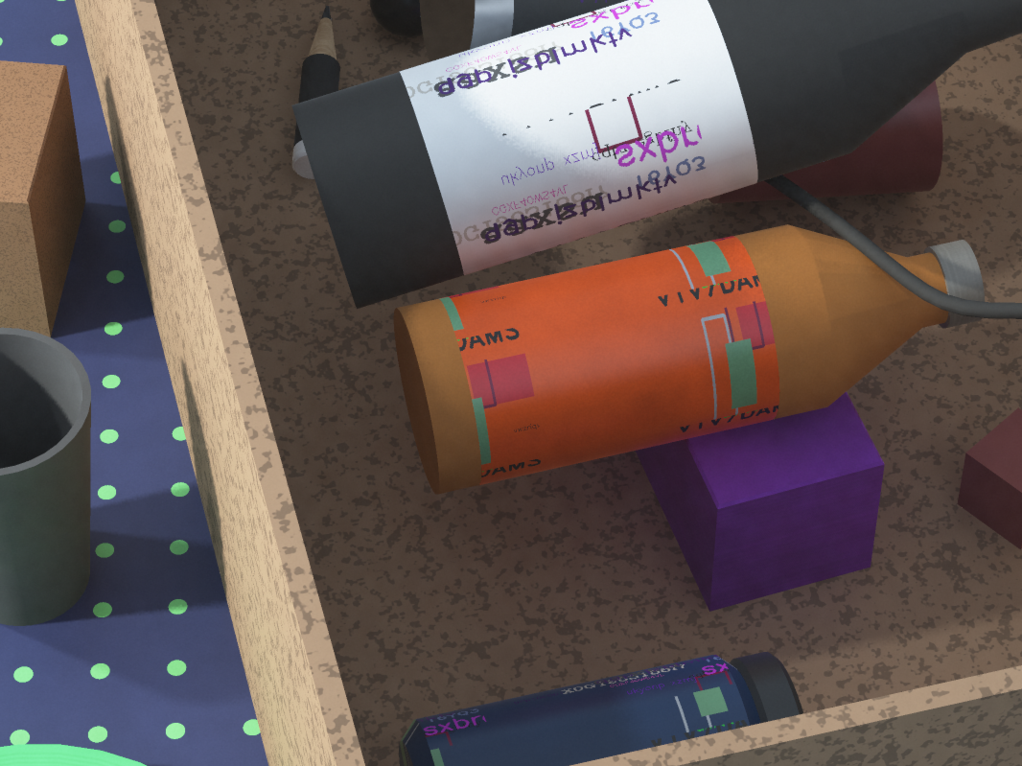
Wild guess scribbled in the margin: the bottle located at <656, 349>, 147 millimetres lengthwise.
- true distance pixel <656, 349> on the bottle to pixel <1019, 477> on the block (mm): 165
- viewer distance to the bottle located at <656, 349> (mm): 1128
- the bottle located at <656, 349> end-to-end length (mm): 183
